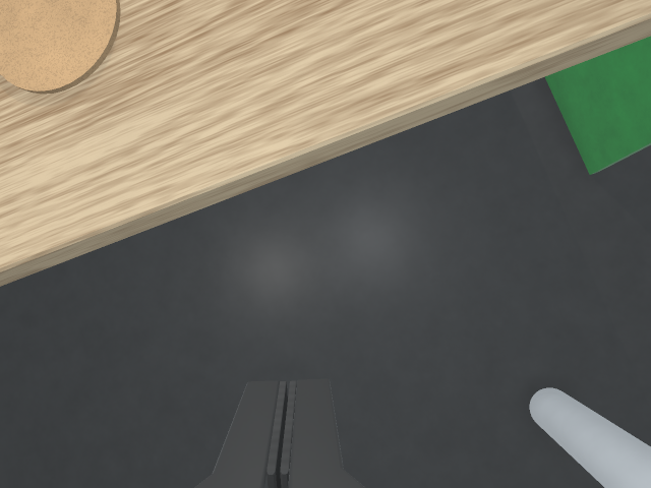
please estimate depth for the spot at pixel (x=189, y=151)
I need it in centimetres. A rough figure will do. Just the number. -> 25
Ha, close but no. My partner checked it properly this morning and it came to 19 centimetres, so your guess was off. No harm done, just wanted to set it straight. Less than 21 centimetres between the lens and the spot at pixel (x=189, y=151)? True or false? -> True.
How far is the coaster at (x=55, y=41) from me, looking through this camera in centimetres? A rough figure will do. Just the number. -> 21
